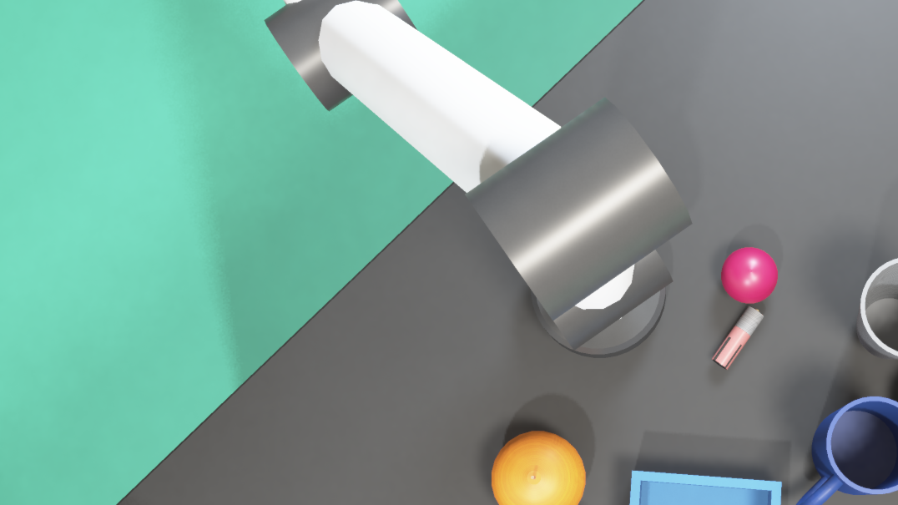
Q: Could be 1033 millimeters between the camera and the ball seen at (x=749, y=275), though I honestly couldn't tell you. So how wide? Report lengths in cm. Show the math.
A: Distance from the camera ≈ 104.9 cm
Edges: (721, 275), (777, 275)
Size in the image = 777 - 721 = 56 px
Focal length ≈ 1400 px
Actual size = distance from the camera × size in the image / focal length = 104.9 × 56 / 1400 = 4.2 cm
